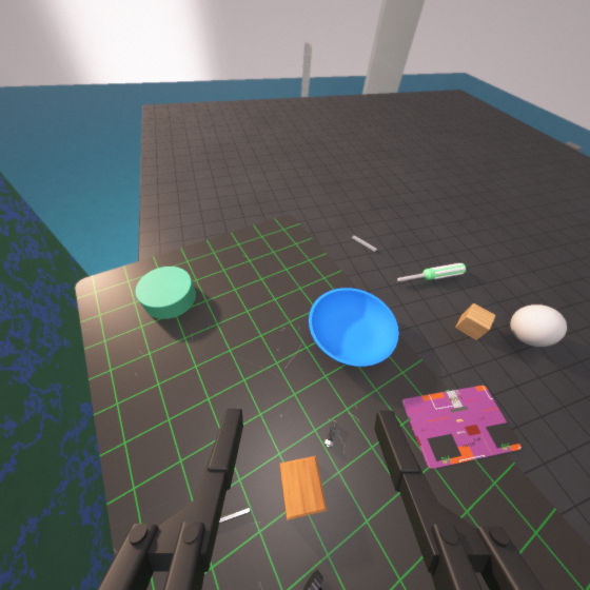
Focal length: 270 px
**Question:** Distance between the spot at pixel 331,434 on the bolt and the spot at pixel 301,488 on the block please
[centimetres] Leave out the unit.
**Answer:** 4.6

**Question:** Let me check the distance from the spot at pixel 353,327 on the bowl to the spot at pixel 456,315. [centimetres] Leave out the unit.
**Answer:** 12.5

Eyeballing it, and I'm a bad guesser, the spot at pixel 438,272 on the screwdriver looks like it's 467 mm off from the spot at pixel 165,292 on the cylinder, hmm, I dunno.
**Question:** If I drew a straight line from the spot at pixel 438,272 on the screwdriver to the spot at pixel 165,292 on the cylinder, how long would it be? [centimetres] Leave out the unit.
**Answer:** 31.1

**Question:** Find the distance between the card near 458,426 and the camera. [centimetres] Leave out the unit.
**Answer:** 23.2

